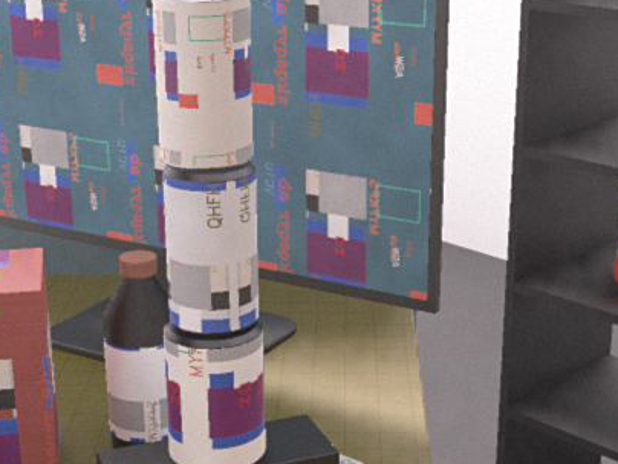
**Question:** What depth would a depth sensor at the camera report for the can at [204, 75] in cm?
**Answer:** Roughly 86.2 cm

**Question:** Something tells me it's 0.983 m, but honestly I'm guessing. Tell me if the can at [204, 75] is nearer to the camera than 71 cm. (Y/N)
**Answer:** N

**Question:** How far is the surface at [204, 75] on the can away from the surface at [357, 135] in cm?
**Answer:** Roughly 28.2 cm

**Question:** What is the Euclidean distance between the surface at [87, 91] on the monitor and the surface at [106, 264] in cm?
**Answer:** Roughly 27.6 cm

